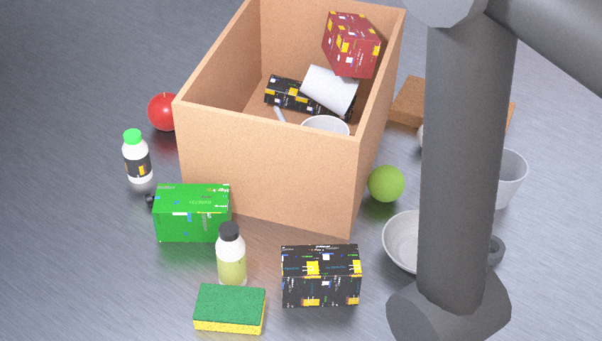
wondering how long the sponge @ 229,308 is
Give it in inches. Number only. 4
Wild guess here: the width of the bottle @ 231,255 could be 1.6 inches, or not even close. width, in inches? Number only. 1.7
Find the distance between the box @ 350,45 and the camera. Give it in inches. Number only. 44.9
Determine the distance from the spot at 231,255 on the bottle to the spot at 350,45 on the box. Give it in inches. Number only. 17
